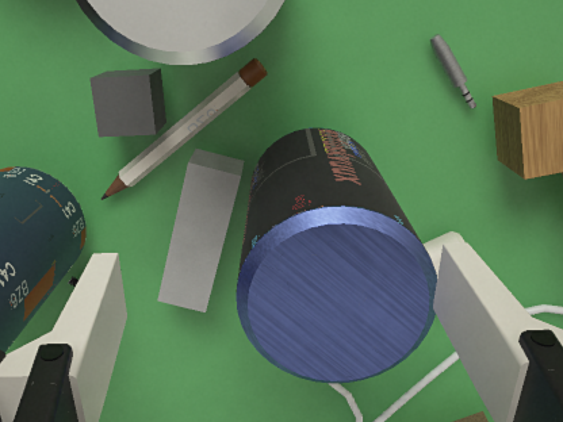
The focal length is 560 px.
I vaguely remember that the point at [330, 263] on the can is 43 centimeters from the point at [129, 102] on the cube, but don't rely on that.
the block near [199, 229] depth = 27.4 centimeters
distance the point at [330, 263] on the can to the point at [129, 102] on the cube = 13.2 centimeters
